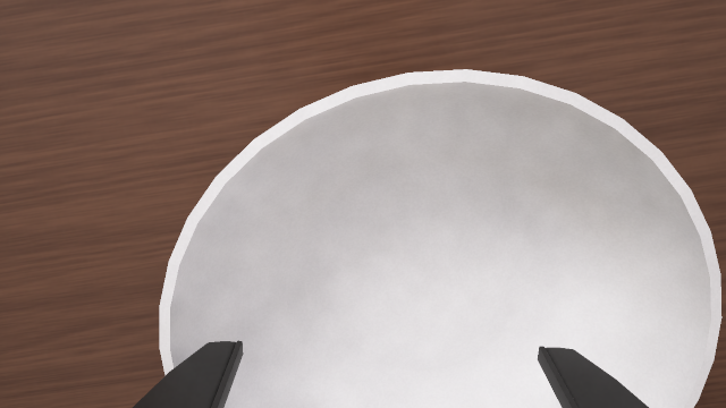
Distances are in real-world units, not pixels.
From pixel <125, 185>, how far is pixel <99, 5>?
5.7 cm
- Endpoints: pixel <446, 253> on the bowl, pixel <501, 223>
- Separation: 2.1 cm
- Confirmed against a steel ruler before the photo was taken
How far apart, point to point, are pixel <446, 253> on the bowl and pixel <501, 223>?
2.1 cm
